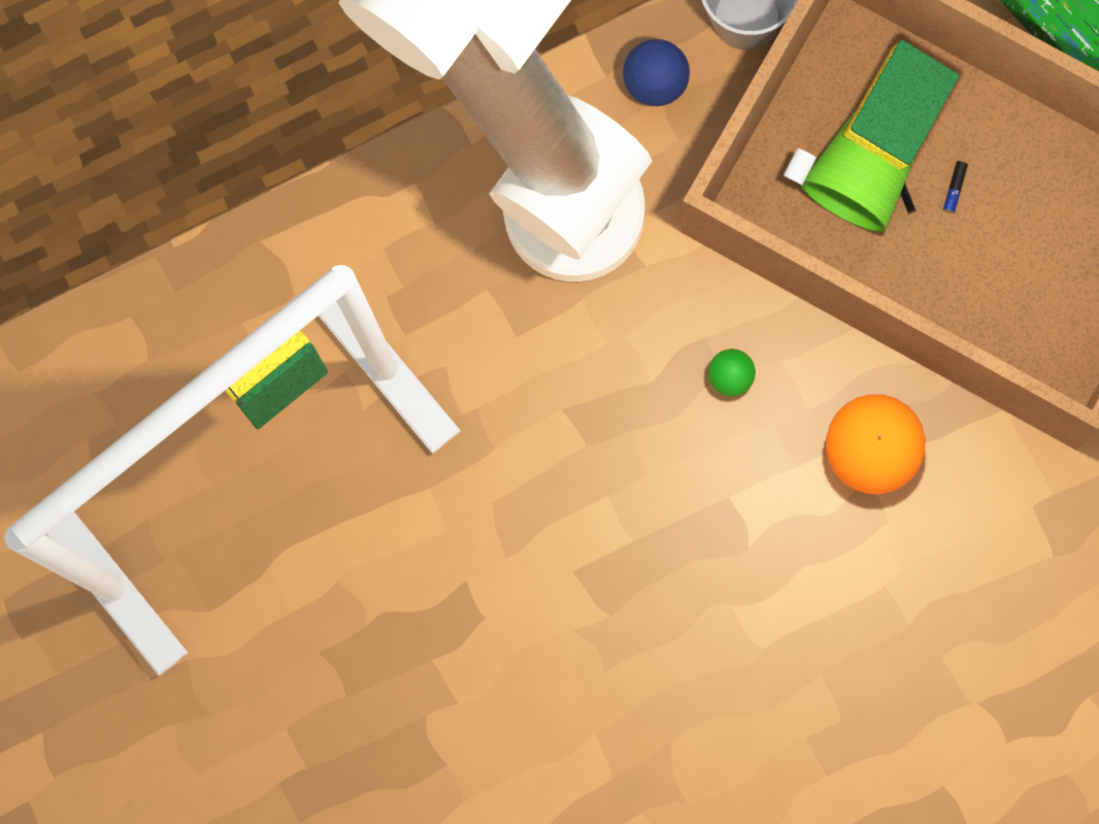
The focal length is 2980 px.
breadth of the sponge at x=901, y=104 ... 0.2 ft
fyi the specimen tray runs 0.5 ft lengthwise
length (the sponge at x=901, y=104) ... 0.3 ft
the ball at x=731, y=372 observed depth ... 8.1 ft
